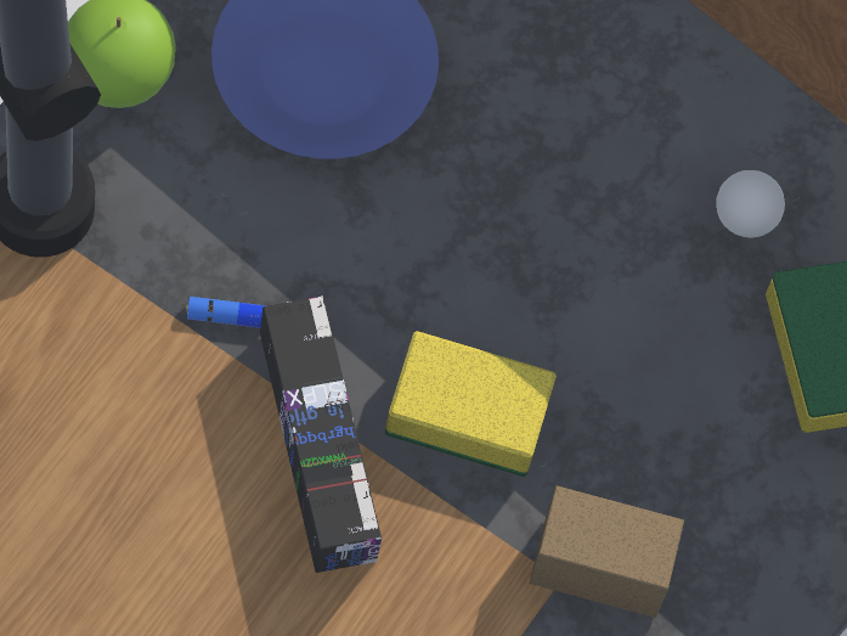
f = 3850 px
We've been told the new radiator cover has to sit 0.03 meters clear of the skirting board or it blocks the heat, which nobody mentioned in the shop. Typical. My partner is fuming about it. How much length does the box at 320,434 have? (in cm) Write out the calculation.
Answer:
Distance ≈ 235.4 cm
Opposite edges: (289, 302), (351, 566)
Size in the image = √((351 − 289)² + (566 − 302)²) = 271 px
Physical size = distance × size in the image ÷ focal length = 235.4 × 271 ÷ 3850 = 16.6 cm
